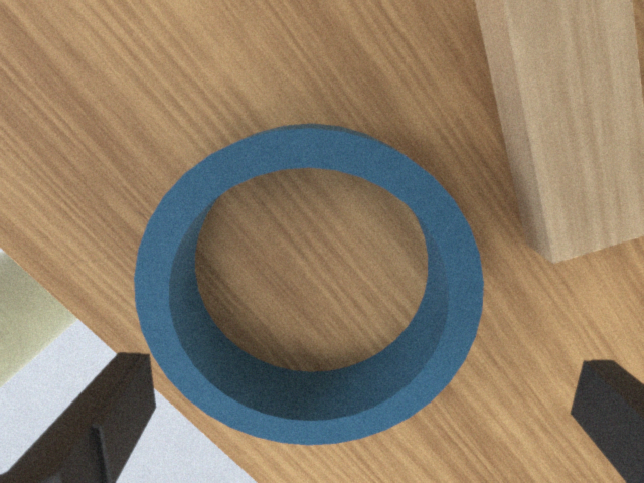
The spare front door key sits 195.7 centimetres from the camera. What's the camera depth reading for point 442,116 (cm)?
12
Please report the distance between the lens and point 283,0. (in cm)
11.1
